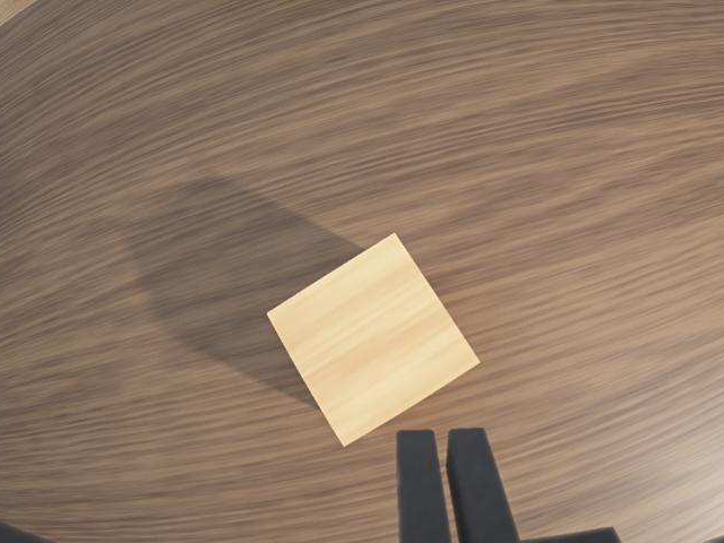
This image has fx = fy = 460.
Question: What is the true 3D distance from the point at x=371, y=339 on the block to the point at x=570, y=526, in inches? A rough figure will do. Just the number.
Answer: 5

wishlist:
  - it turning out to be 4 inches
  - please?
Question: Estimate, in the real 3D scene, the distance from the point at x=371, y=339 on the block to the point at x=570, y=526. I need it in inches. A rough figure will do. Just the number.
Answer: 5

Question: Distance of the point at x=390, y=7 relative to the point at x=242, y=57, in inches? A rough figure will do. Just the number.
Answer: 4

